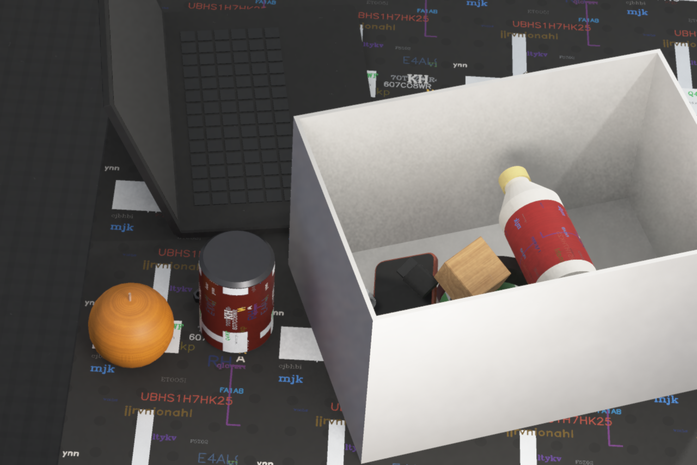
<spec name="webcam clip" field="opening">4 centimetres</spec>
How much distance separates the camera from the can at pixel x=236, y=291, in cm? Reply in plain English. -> Looks like 212 cm.
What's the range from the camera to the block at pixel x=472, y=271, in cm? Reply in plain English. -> Roughly 208 cm from the viewpoint.
